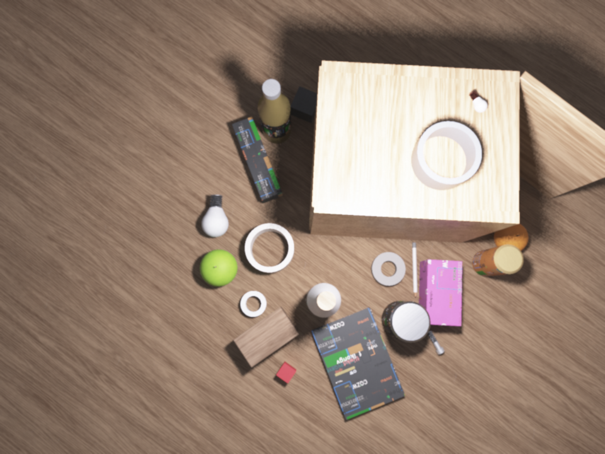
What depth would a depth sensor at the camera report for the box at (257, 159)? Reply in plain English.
108.8cm or so.
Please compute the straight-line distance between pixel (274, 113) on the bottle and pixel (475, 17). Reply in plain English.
It comes to 52.9cm.
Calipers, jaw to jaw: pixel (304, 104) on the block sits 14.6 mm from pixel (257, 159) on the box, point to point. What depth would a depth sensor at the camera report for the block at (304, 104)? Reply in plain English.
The camera is 109.4cm from the block at (304, 104).
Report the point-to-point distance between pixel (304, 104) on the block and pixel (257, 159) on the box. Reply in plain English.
I think there's been a mix-up: it looks like 14.6cm, not 14.6 mm.
